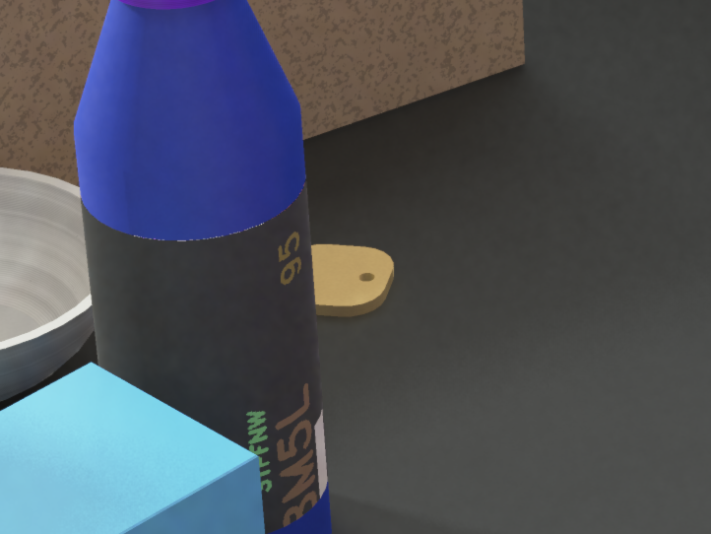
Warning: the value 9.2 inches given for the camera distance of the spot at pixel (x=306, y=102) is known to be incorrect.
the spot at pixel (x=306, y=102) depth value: 41.2 inches
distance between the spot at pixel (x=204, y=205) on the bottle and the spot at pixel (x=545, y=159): 8.8 inches
